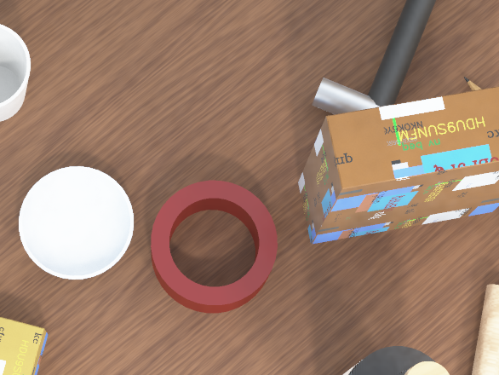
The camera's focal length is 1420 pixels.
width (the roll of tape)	0.1 m
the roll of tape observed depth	1.2 m
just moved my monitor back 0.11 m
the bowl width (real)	0.1 m
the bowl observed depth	1.2 m
